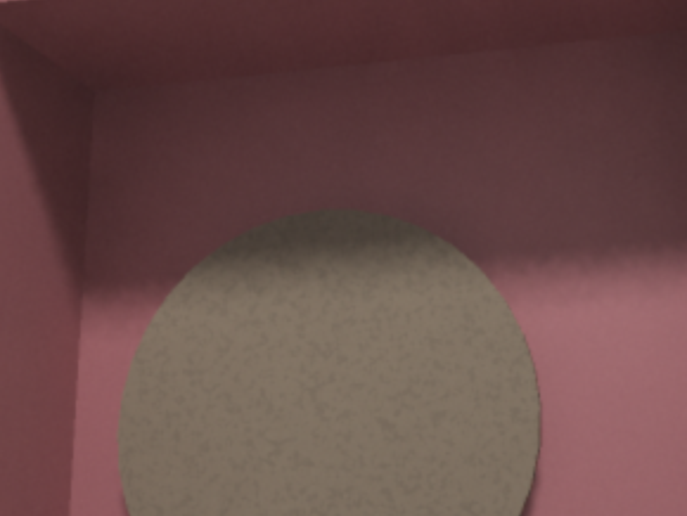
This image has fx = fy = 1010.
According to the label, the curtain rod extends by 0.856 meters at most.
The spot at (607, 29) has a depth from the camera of 0.206 meters.
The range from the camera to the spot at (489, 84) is 0.216 meters.
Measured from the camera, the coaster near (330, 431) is 0.205 meters away.
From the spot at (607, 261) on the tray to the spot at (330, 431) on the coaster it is 0.066 meters.
